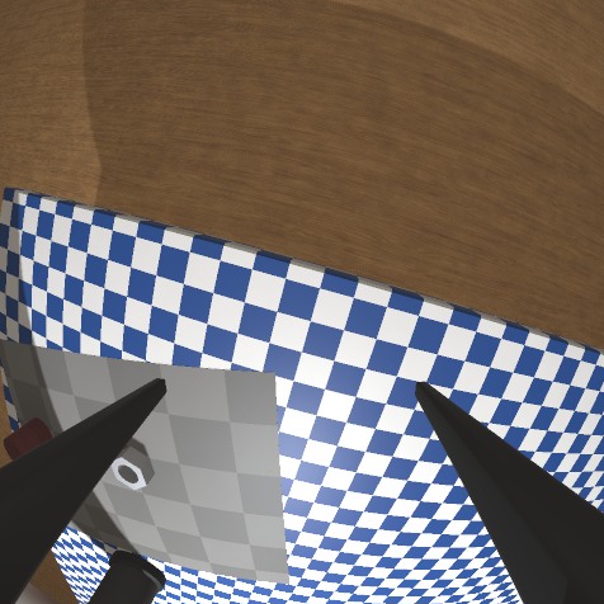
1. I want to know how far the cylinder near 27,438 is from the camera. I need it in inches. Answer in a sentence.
It's 11 inches away.
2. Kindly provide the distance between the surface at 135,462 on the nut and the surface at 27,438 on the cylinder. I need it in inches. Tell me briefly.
Approximately 6 inches.
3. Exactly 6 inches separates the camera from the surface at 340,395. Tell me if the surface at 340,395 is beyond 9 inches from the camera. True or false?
False.
